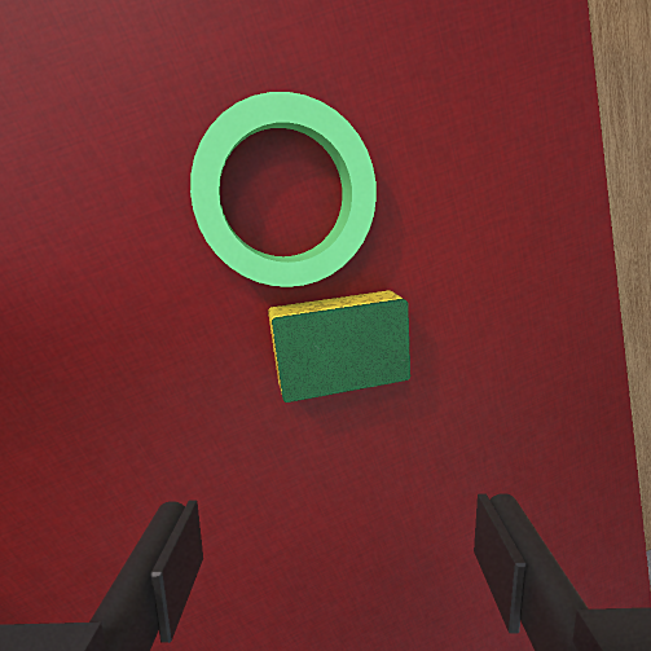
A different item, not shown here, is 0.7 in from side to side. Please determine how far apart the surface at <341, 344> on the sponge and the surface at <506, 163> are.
6.6 in
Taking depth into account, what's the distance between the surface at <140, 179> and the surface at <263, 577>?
12.3 in
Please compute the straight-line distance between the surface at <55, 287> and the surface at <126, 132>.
3.9 in
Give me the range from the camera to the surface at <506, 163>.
11.9 in
